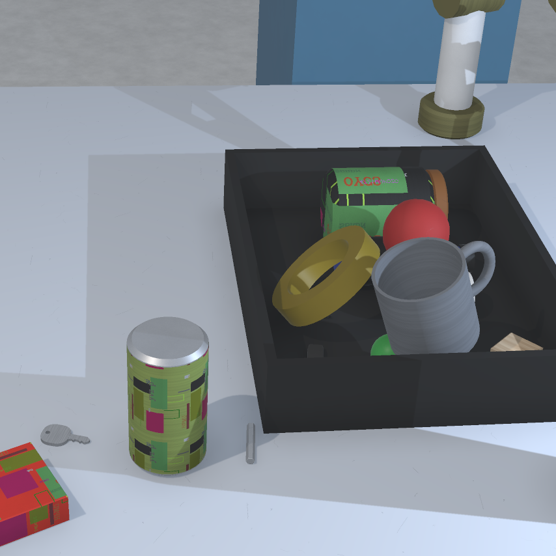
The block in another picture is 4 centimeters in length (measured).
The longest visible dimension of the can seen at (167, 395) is 13 centimeters.
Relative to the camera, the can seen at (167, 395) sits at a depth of 94 centimeters.
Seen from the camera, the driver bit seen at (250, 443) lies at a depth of 102 centimeters.
